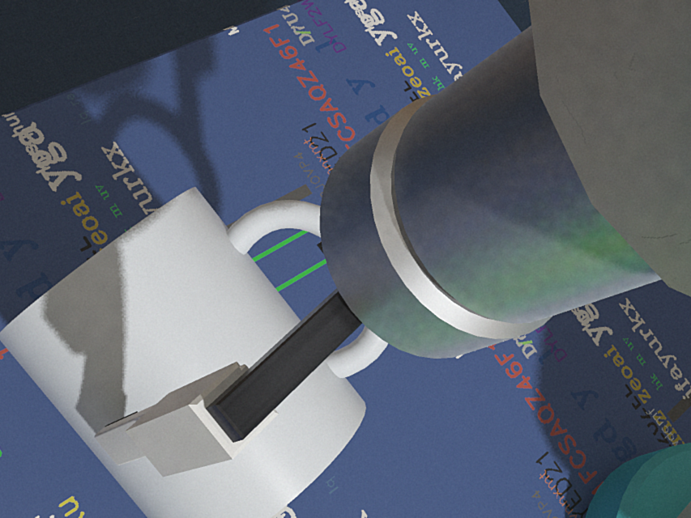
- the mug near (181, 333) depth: 29 cm
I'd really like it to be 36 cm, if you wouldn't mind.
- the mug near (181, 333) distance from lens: 29 cm
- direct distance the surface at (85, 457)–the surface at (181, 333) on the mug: 14 cm
